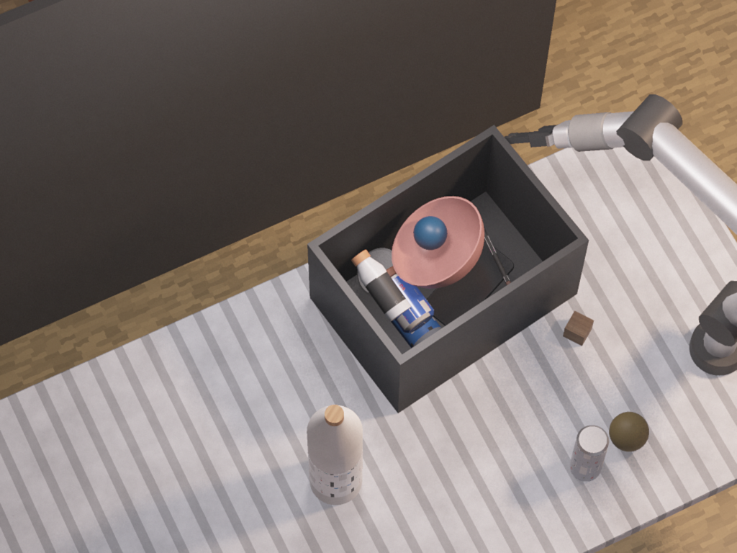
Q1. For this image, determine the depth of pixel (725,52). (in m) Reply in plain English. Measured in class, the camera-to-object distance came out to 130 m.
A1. About 4.86 m, going by the photo. Is 130 m a typo?

